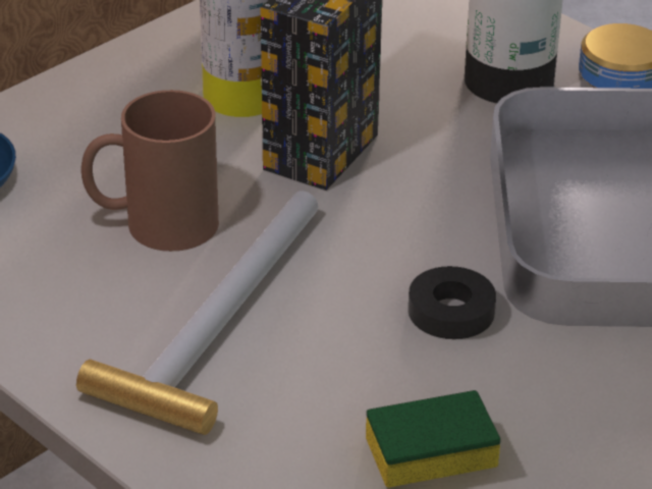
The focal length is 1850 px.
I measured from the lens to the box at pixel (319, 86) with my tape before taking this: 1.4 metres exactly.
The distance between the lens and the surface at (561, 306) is 1.32 metres.
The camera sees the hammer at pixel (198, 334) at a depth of 1.29 metres.
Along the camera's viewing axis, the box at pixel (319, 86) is 1.4 metres out.
